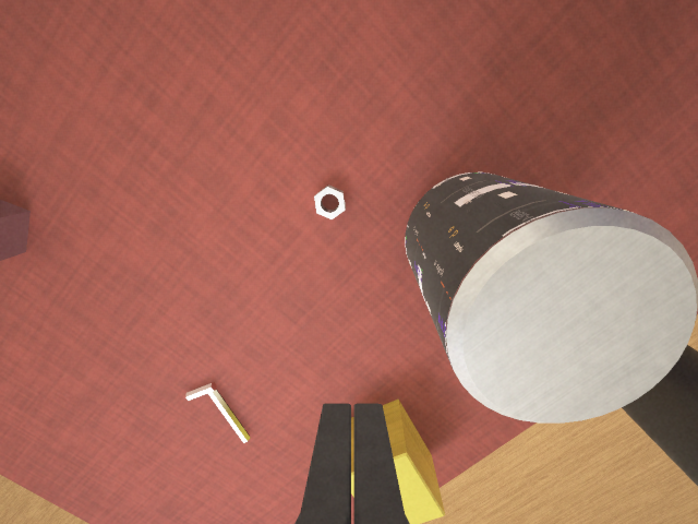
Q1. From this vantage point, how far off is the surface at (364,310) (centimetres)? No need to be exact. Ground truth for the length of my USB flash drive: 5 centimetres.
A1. Around 22 centimetres.

